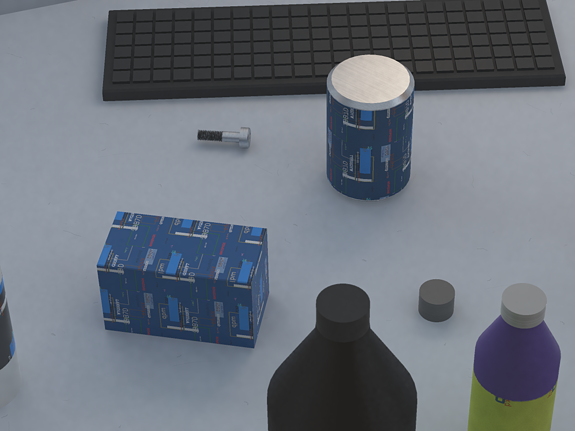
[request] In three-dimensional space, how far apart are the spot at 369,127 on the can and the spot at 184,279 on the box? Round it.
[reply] 22 centimeters.
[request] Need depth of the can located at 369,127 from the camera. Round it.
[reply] 135 centimeters.
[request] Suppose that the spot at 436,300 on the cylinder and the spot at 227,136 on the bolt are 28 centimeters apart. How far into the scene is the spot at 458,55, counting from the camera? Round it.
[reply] 156 centimeters.
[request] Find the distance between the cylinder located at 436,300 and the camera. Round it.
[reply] 131 centimeters.
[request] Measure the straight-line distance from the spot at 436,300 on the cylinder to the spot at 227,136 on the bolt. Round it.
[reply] 28 centimeters.
